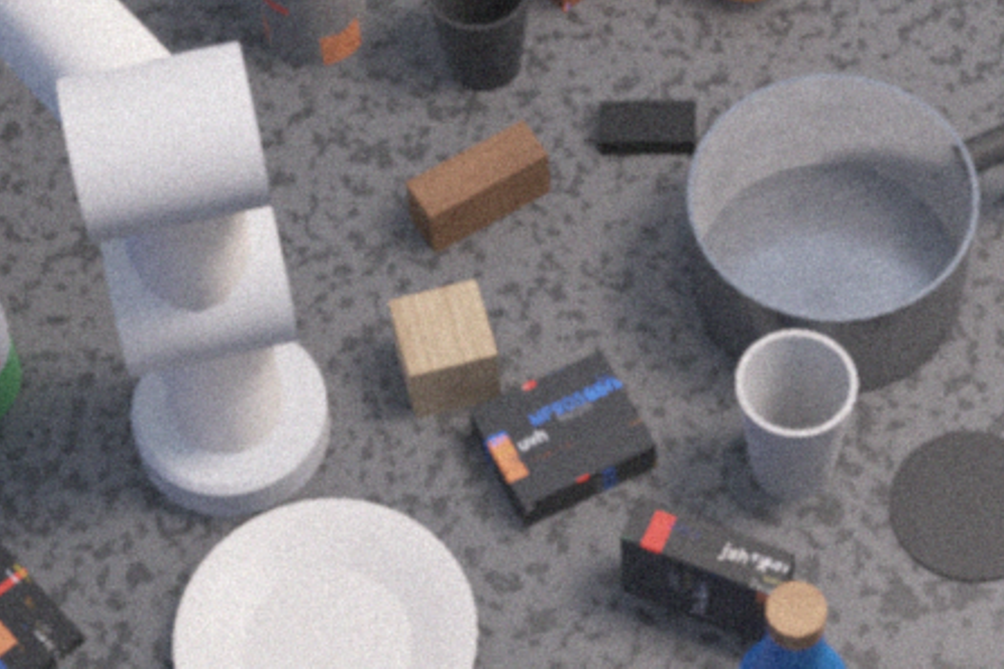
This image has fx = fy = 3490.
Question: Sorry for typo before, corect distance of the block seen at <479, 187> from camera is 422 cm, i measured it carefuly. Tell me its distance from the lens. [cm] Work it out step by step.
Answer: Distance = 422.0 cm (given)
So the depth is 422.0 cm.
